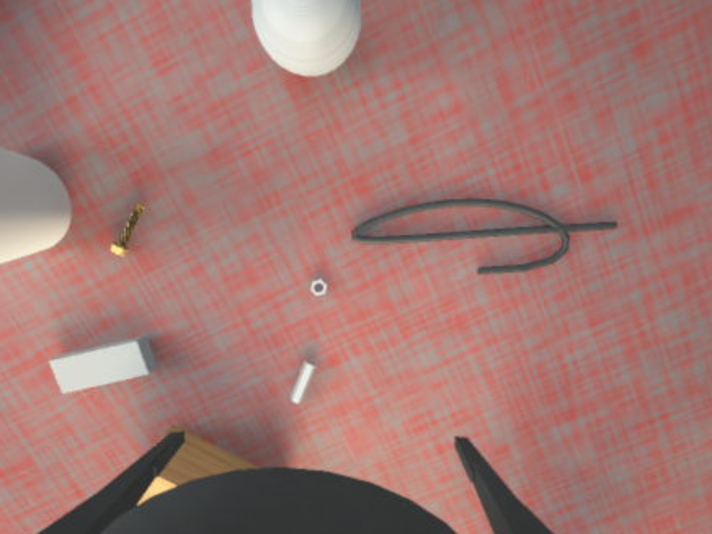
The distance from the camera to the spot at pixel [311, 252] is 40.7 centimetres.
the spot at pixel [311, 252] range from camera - 40.7 centimetres.
